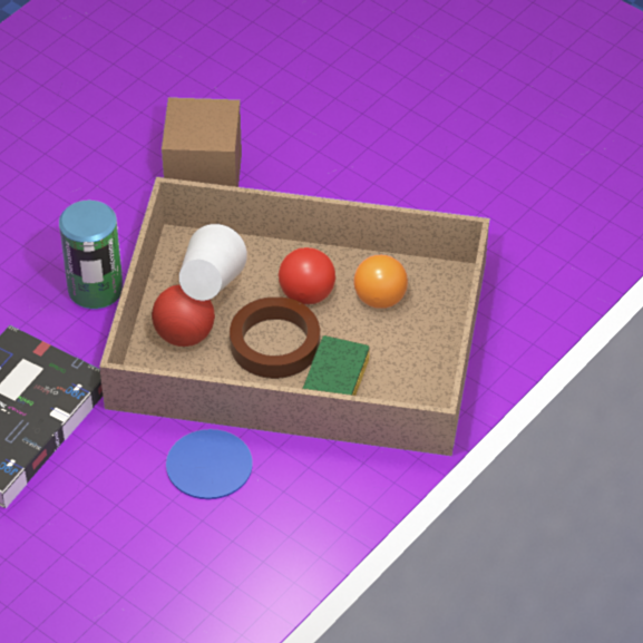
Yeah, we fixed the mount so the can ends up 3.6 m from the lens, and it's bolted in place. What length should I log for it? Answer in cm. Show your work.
Distance from the camera = 360.0 cm (your figure)
Endpoints: (85, 200), (96, 308)
Apparent size = √((96 − 85)² + (308 − 200)²) = 109 px
Focal length ≈ 2240 px
Real size = distance from the camera × apparent size ÷ focal length = 360.0 × 109 ÷ 2240 = 17.5 cm
